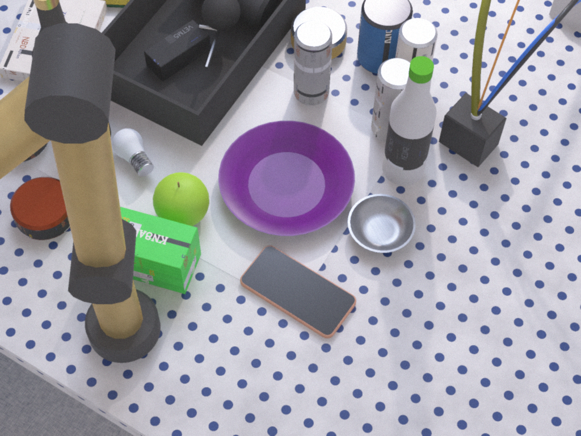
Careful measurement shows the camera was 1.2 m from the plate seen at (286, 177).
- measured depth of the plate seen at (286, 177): 1.2 m
